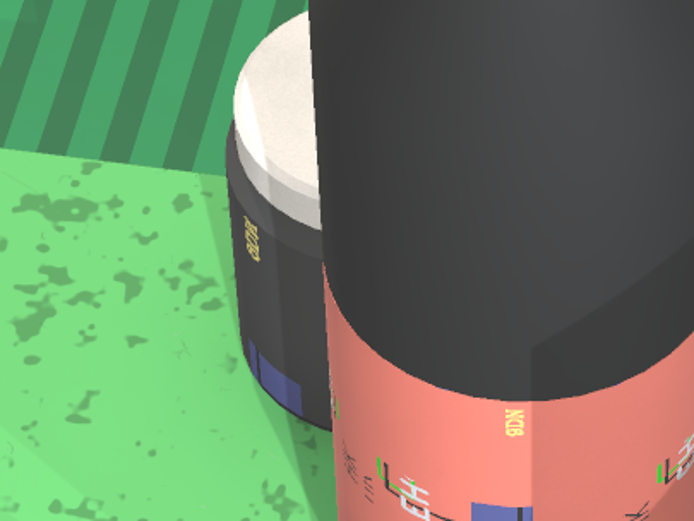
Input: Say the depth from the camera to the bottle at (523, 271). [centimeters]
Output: I'd estimate 79.8 centimeters.
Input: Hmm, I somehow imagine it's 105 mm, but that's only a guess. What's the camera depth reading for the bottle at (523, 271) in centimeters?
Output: Maybe 79.8 centimeters.
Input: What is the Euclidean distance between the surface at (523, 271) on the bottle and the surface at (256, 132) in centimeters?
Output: My estimate is 18 centimeters.
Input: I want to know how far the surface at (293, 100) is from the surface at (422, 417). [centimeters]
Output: They're about 15 centimeters apart.
